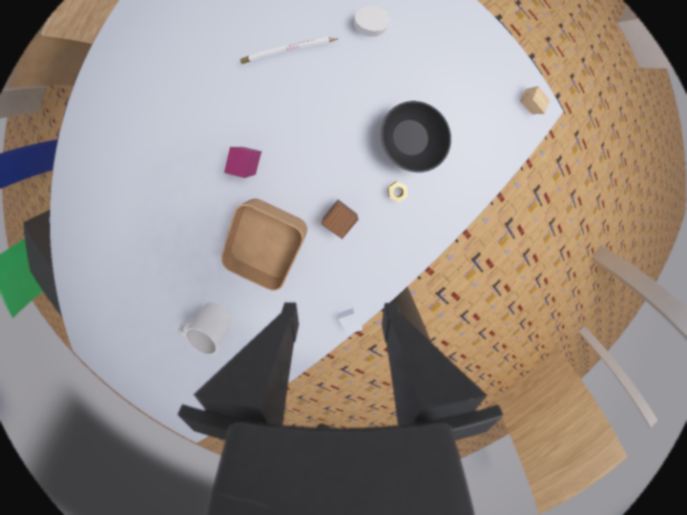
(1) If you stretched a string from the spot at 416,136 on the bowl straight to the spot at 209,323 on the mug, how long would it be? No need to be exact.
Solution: Around 0.46 m, point to point.
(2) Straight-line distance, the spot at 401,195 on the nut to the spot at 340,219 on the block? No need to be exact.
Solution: approx 0.1 m
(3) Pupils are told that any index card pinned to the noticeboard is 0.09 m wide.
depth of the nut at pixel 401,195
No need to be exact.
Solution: It's 0.33 m away.
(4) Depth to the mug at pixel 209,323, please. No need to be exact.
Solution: Roughly 0.37 m from the viewpoint.
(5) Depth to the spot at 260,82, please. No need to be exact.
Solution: Around 0.26 m.
